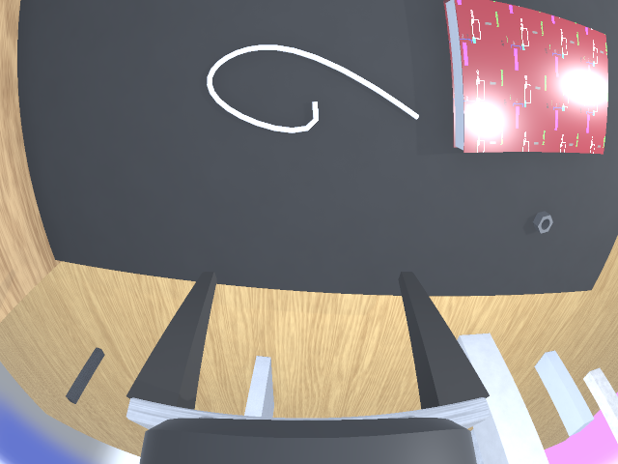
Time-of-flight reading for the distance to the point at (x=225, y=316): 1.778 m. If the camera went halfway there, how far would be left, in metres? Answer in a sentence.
That would be 0.889 m.
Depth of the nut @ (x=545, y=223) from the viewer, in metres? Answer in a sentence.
Along the camera's viewing axis, the nut @ (x=545, y=223) is 0.44 m out.
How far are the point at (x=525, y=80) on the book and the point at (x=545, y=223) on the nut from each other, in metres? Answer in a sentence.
A string stretched from the point at (x=525, y=80) on the book to the point at (x=545, y=223) on the nut would measure 0.282 m.
